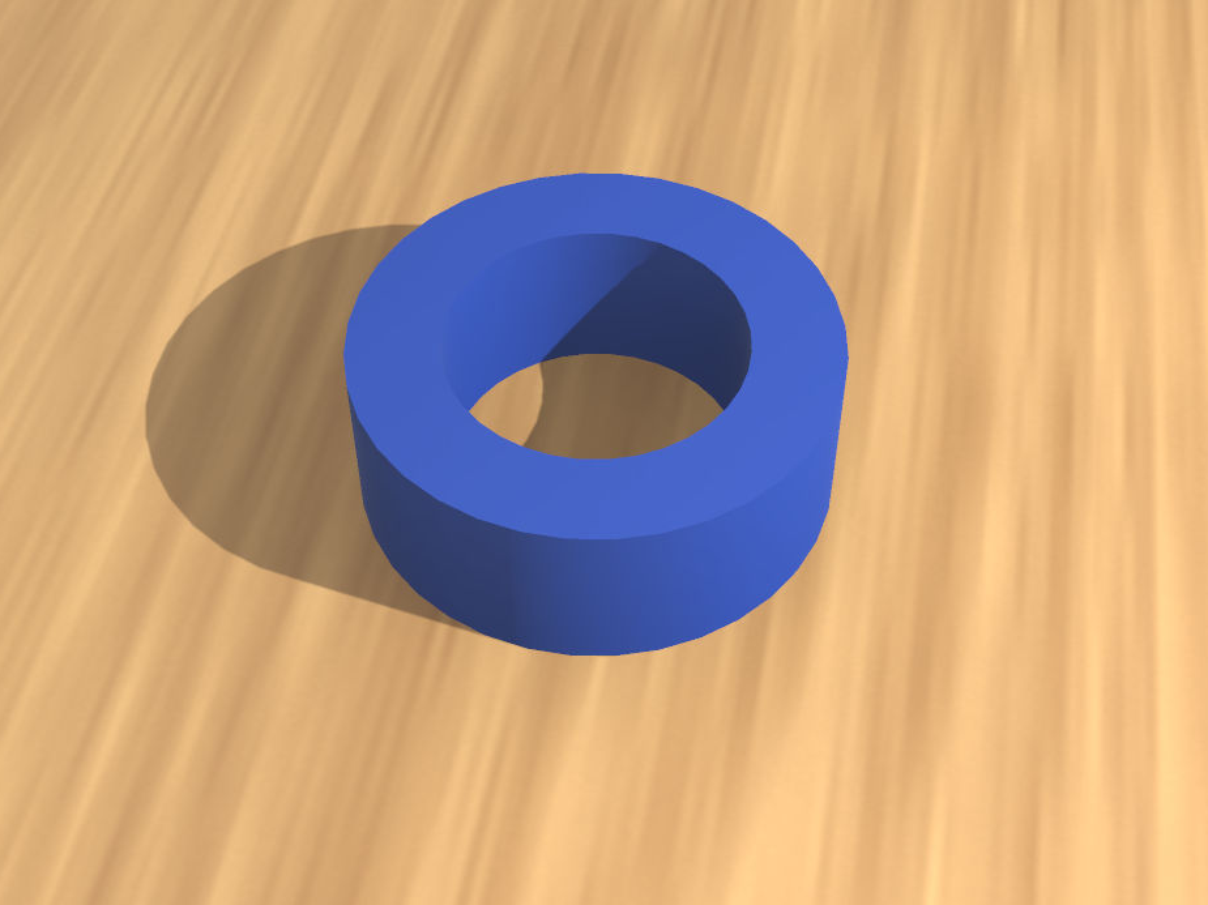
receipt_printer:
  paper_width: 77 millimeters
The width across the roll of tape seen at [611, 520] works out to 49 millimeters.
